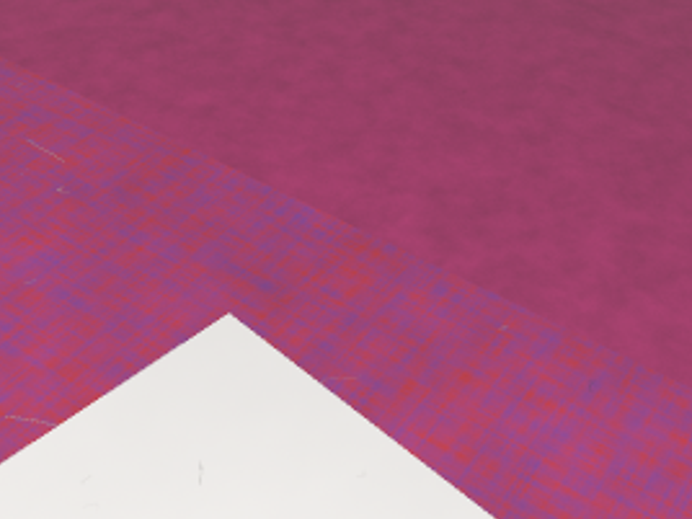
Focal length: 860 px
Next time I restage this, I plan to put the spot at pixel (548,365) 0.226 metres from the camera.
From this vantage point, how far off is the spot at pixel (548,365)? 0.338 metres
